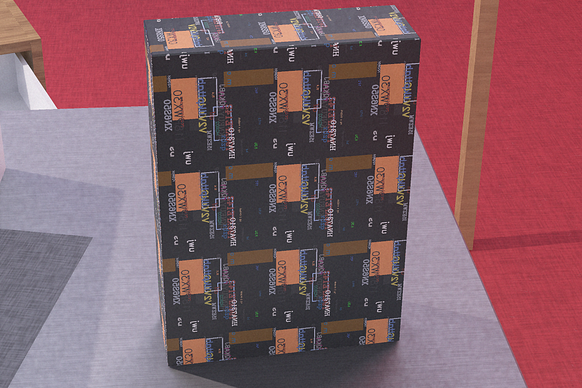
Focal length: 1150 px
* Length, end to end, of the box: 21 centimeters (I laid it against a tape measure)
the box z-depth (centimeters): 64.7
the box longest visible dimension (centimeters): 21
